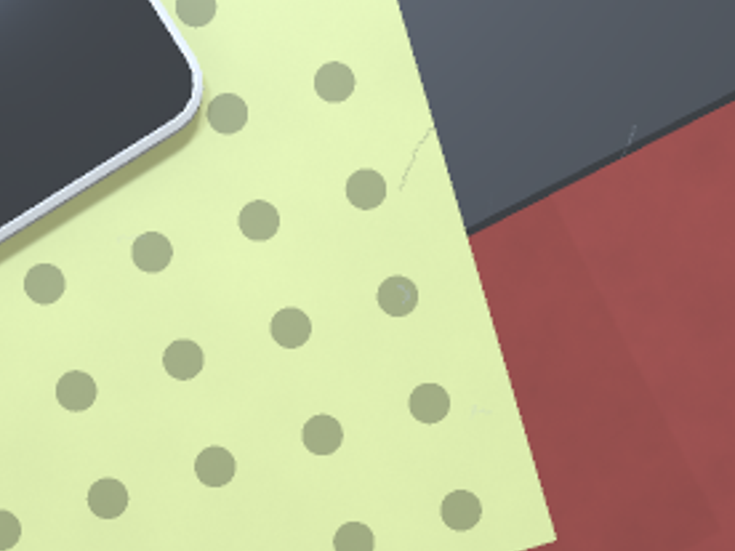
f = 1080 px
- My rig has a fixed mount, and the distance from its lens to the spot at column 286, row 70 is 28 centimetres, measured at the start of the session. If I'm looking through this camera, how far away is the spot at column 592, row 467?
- 136.8 centimetres
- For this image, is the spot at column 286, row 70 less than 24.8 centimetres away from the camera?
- no
